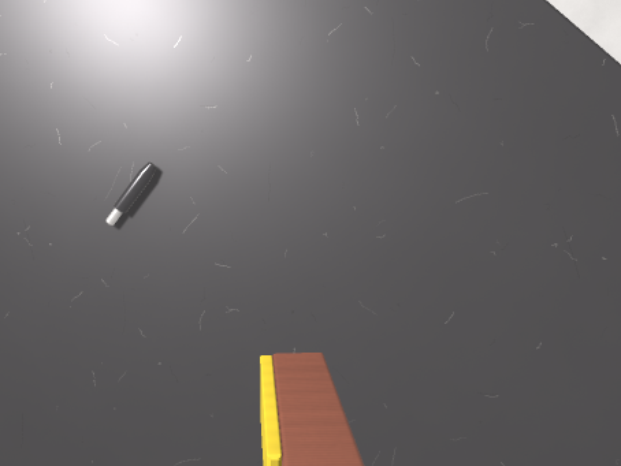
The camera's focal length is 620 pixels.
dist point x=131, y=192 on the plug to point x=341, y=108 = 12.9 cm
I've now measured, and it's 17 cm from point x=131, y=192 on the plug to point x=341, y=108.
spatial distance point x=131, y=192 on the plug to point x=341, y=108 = 17 cm
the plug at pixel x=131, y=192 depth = 46.7 cm
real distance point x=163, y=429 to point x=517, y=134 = 33.8 cm
